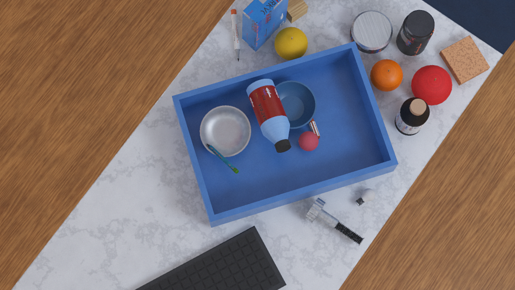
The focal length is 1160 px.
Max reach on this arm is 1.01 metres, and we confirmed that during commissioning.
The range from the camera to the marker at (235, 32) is 2.37 metres.
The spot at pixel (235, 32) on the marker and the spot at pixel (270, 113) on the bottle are 0.23 metres apart.
